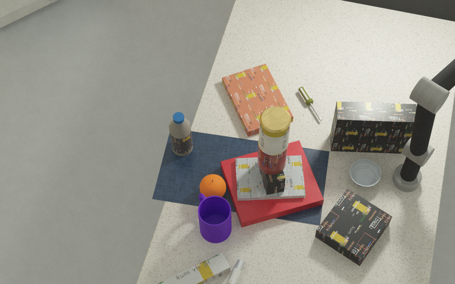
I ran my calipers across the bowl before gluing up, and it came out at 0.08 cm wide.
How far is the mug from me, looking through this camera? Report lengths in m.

1.98 m.

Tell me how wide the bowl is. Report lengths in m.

It looks closer to 0.08 m, so I'd double-check that 0.08 cm.

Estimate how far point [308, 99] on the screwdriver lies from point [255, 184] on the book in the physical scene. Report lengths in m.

0.33 m.

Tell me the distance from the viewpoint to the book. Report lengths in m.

1.98 m.

